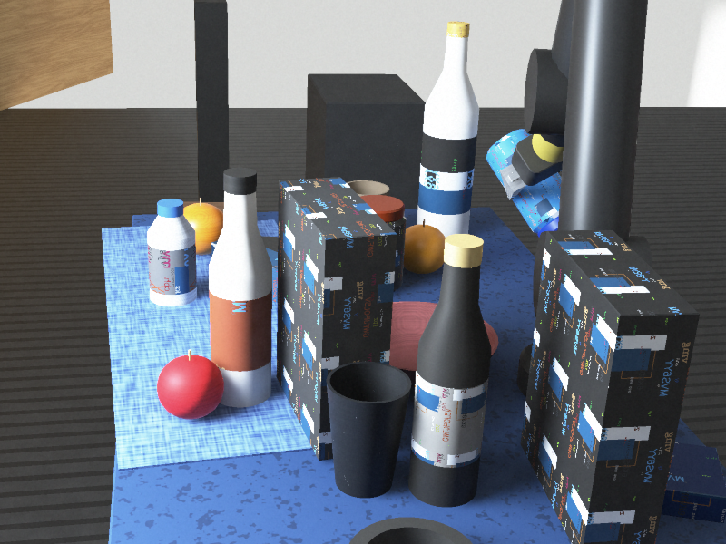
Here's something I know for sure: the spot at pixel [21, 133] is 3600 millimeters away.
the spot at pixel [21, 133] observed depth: 3600 millimeters
